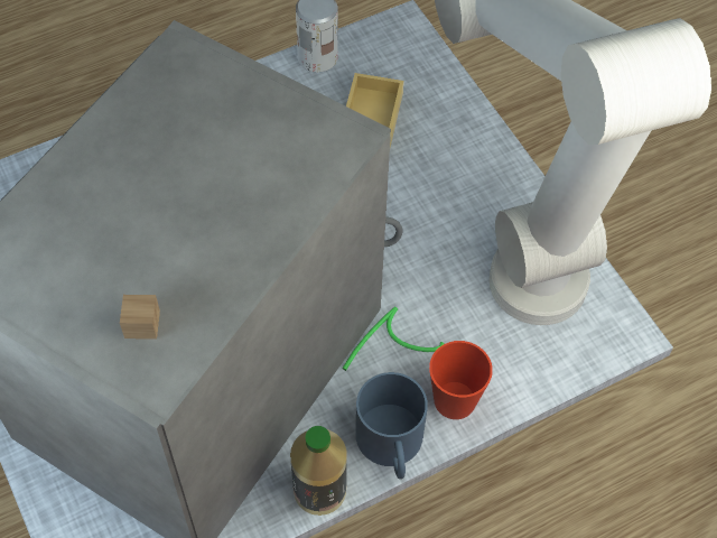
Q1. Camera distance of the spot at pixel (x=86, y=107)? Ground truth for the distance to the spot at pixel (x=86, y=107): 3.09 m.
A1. 3.09 m

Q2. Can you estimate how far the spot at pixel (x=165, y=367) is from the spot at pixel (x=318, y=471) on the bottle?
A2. 0.32 m

